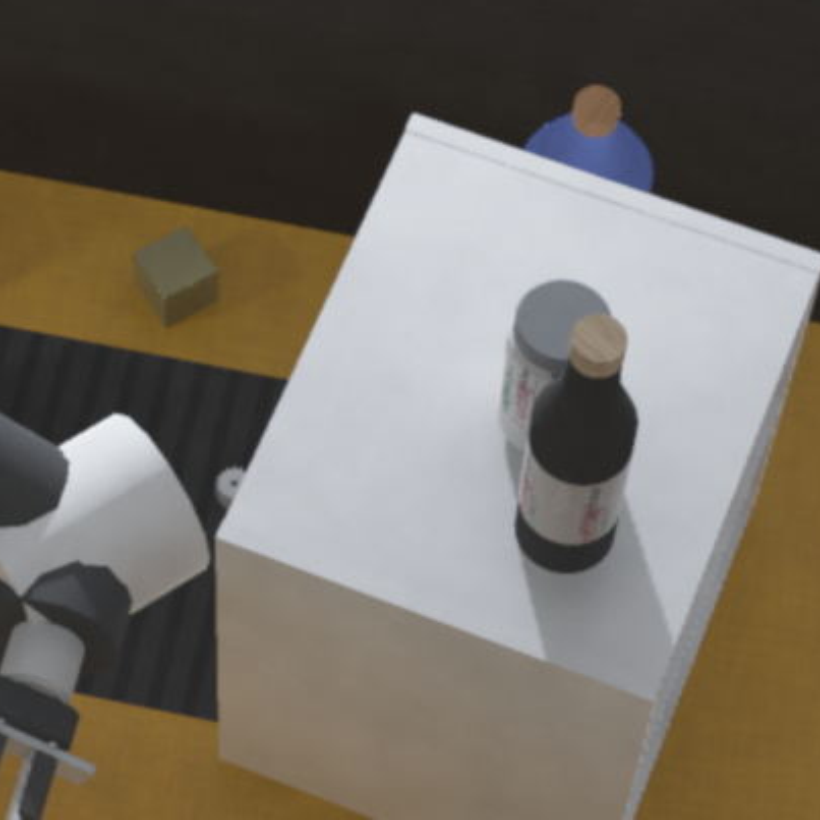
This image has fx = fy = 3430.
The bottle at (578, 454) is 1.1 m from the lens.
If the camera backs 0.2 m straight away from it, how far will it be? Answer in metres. 1.3 m.
